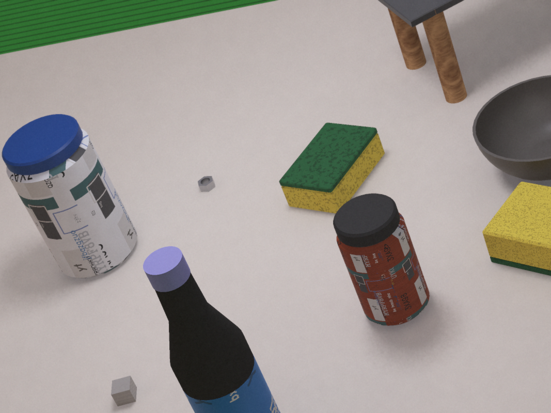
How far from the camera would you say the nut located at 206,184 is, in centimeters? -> About 143.6cm.
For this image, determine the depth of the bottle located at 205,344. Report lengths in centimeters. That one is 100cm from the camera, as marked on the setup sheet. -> 100cm.
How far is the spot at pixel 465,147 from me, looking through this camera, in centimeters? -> About 135.5cm.
